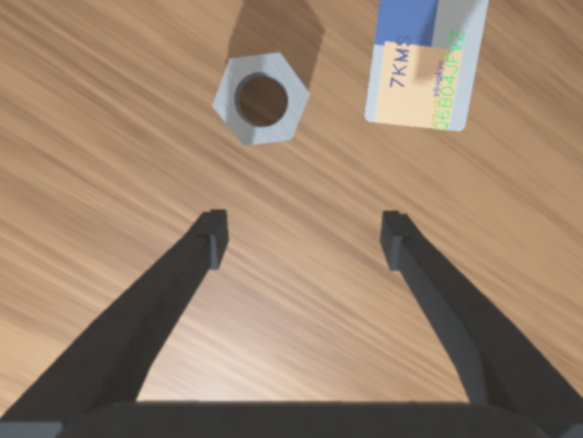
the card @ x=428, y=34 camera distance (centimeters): 17.5
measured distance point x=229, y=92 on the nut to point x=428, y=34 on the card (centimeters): 10.3
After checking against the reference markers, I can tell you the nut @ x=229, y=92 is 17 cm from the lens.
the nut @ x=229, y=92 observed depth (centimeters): 17
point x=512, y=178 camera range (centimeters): 20.7
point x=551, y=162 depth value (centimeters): 20.5
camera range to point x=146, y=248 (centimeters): 21.4
